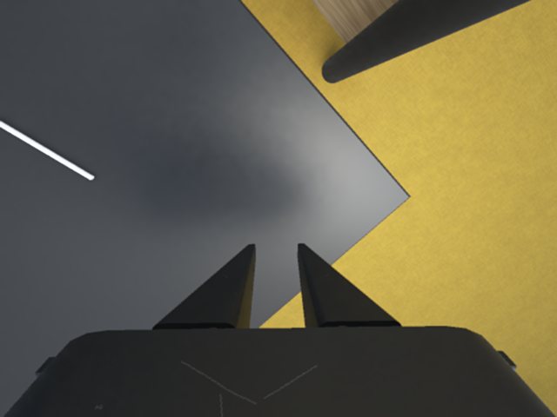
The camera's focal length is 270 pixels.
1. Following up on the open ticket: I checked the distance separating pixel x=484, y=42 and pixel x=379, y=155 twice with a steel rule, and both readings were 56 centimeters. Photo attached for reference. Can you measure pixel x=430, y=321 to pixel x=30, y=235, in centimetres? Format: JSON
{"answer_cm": 172.9}
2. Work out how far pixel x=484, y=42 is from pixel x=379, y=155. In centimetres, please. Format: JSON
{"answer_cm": 56}
